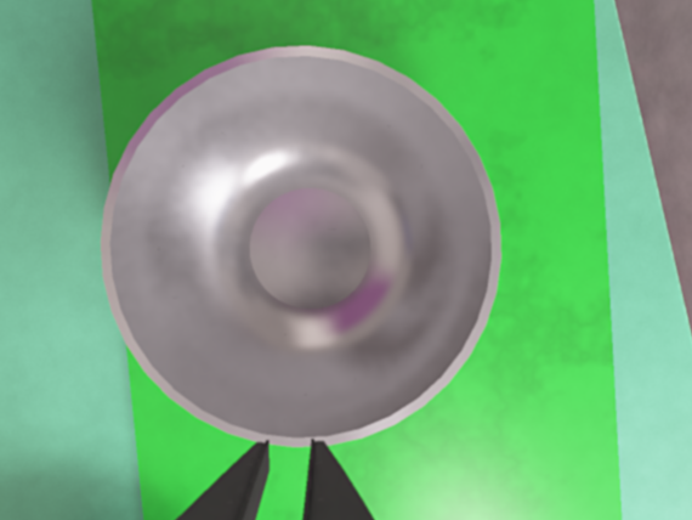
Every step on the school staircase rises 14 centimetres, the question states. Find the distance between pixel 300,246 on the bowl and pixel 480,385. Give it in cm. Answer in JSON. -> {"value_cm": 9.7}
